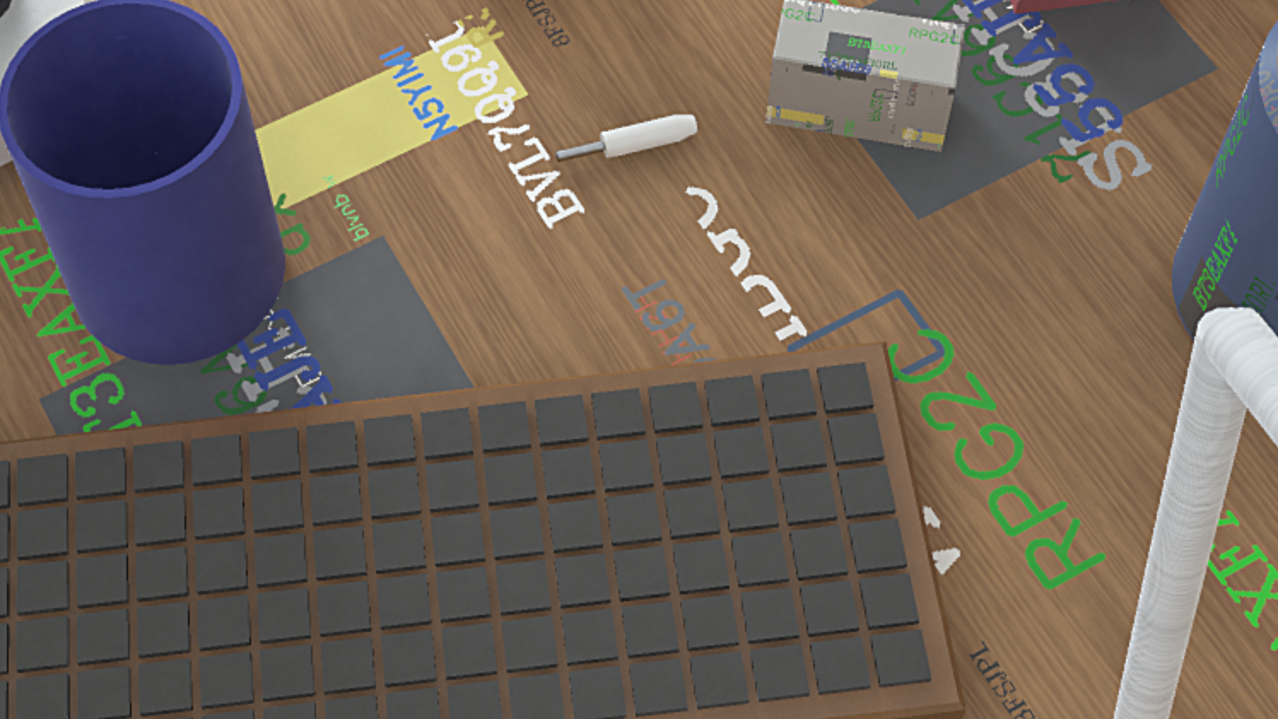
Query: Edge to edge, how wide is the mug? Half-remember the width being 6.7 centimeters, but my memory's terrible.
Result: 7.3 centimeters
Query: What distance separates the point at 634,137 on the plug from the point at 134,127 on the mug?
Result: 17.7 centimeters
